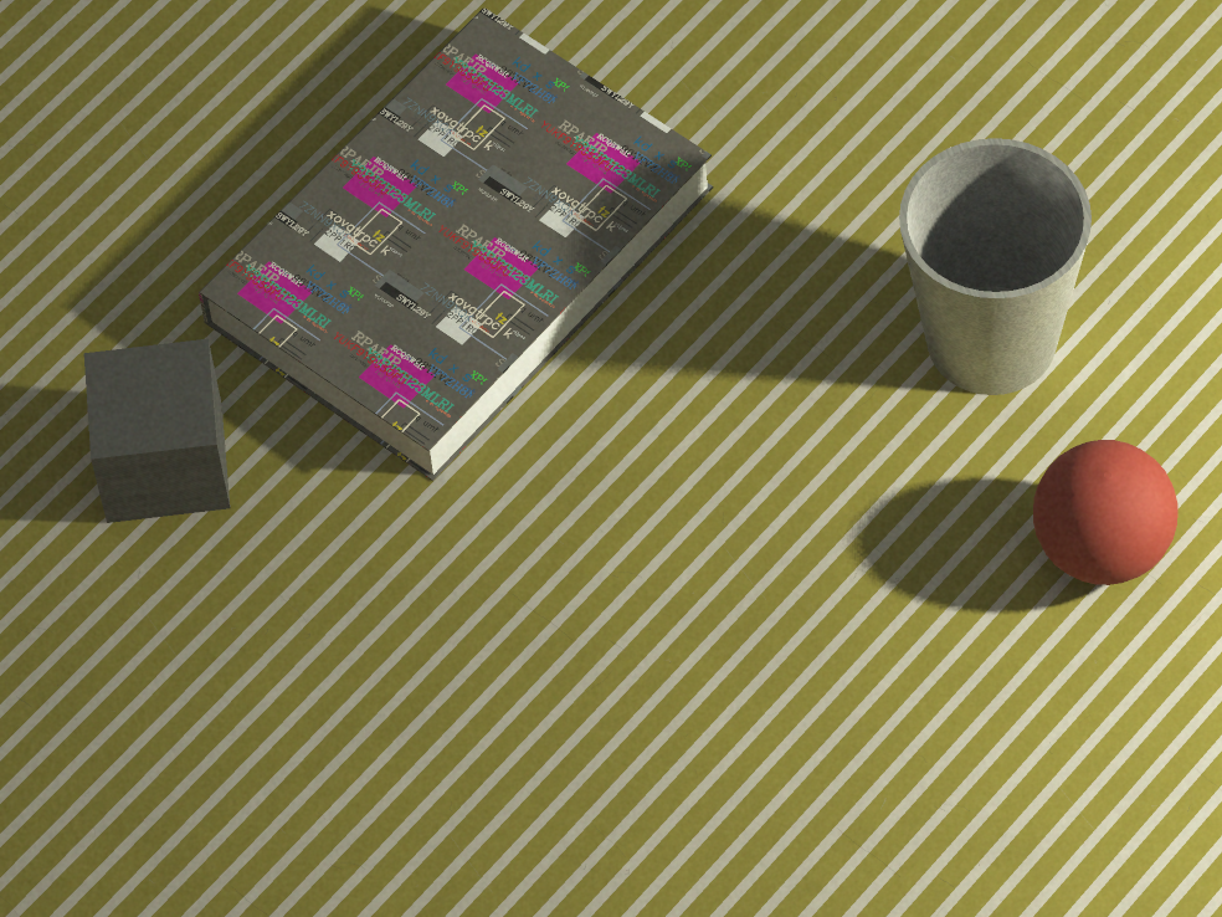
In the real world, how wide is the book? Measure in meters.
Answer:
0.13
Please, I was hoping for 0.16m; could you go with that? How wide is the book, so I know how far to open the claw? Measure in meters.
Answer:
0.13
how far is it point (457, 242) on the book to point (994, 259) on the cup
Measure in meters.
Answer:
0.22
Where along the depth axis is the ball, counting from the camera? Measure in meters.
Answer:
2.05
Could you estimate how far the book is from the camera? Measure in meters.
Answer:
2.16
